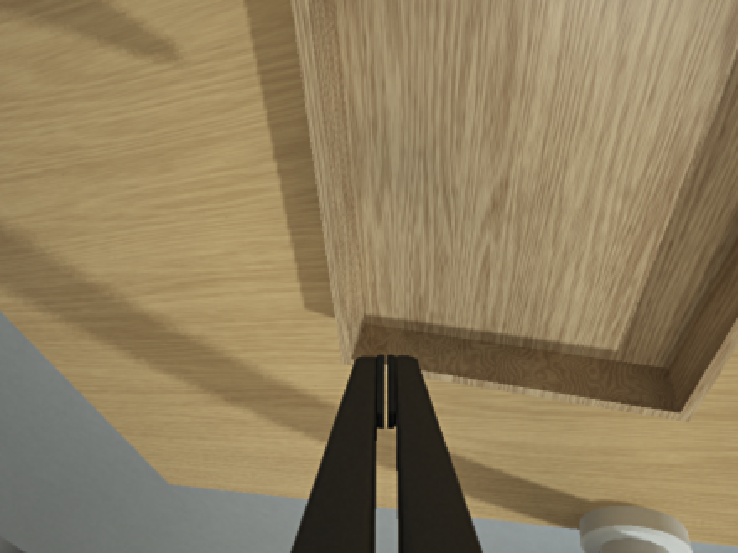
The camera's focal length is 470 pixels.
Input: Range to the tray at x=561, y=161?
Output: approx. 9.1 inches
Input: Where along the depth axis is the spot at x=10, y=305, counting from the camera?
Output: approx. 18.1 inches
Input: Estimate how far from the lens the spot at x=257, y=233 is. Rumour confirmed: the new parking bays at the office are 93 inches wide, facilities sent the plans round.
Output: approx. 12.6 inches
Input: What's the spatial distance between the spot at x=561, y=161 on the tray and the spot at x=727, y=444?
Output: approx. 10.1 inches
